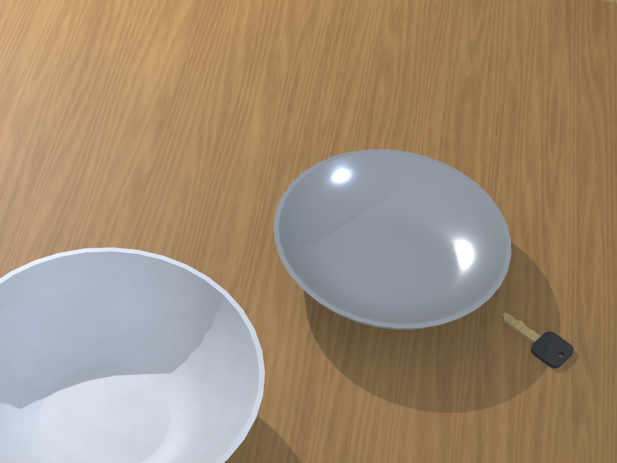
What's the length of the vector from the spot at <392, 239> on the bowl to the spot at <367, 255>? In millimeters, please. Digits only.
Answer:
22
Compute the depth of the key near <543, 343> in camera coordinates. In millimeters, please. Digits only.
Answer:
843
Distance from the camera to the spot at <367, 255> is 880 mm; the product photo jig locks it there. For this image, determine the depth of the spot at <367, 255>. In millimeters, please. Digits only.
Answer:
880
